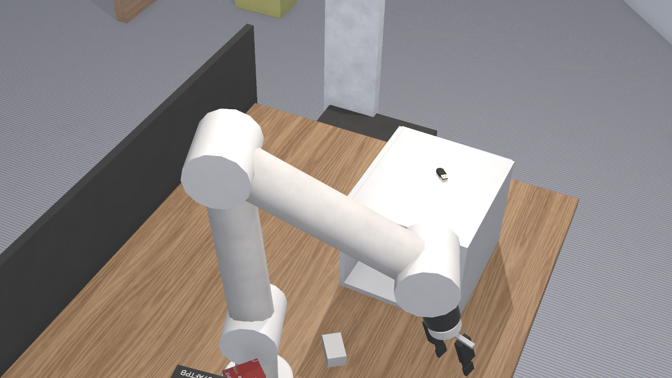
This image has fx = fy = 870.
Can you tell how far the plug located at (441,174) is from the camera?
1.8 m
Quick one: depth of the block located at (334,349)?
1.73 m
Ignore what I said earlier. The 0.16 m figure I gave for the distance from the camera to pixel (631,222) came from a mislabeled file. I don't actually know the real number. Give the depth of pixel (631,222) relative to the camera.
3.43 m
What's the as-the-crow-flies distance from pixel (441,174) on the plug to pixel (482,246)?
0.18 m
